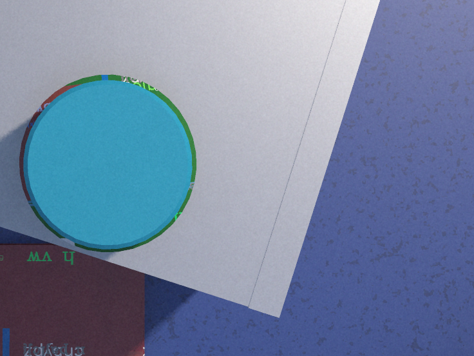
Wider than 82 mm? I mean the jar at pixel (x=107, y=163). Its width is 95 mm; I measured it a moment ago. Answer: Yes
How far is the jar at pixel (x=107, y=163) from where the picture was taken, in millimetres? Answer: 636 mm
